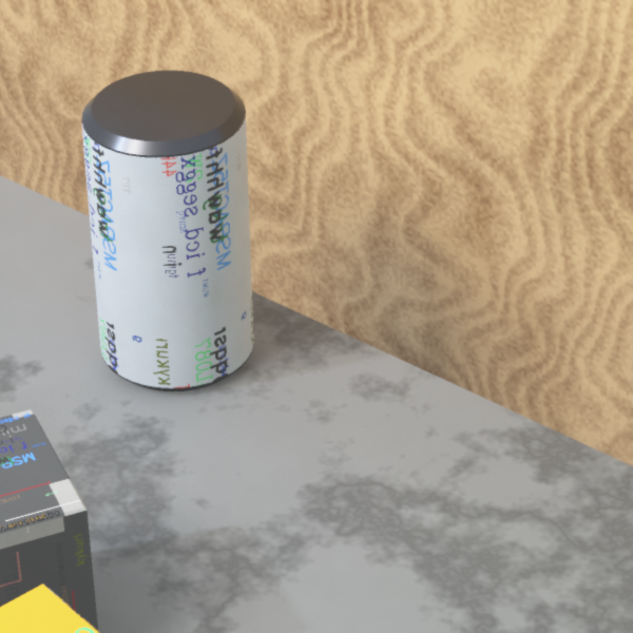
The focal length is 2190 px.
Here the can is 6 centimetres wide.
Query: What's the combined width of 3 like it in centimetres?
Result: 18 centimetres
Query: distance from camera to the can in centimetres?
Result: roughly 81 centimetres
